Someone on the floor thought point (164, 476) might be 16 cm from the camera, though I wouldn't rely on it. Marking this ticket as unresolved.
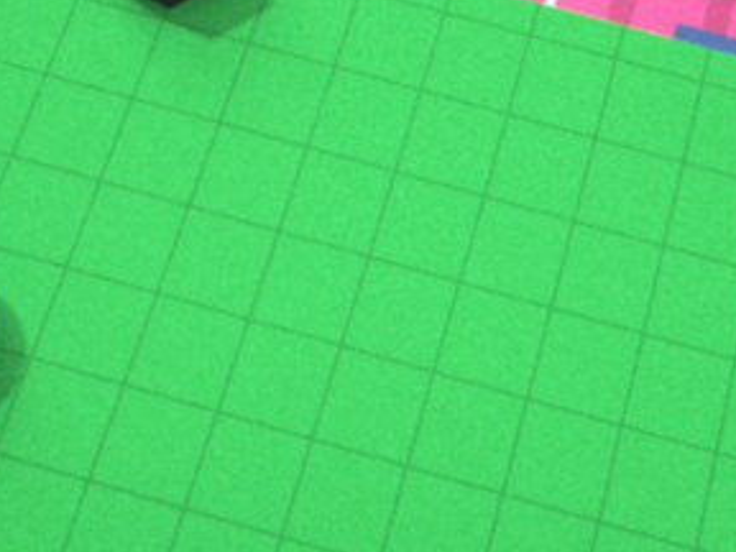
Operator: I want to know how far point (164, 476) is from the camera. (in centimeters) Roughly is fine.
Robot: 18 cm
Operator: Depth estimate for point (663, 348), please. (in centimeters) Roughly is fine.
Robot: 18 cm
